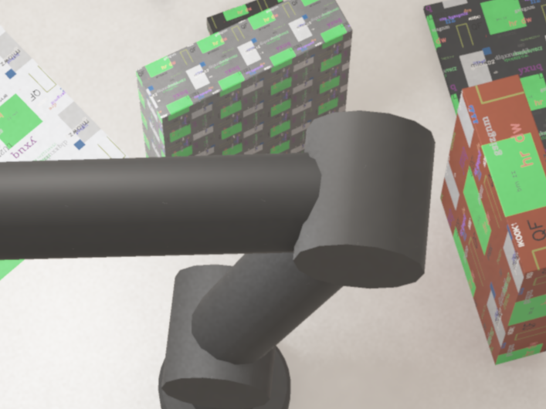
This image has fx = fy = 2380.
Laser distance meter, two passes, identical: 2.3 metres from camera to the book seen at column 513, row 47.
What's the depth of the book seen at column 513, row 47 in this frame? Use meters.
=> 2.3 metres
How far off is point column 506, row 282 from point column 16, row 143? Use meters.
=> 0.52 metres
